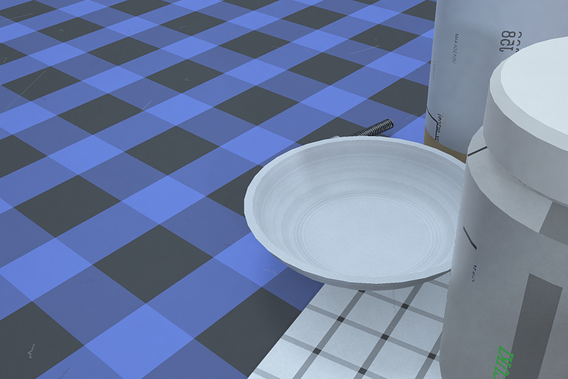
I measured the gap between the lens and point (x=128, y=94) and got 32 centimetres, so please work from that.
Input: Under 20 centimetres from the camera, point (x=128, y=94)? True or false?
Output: False.
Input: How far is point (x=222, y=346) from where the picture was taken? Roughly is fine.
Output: 19 centimetres.
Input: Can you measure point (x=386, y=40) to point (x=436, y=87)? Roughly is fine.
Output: 13 centimetres.
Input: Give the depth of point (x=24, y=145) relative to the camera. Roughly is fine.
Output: 28 centimetres.
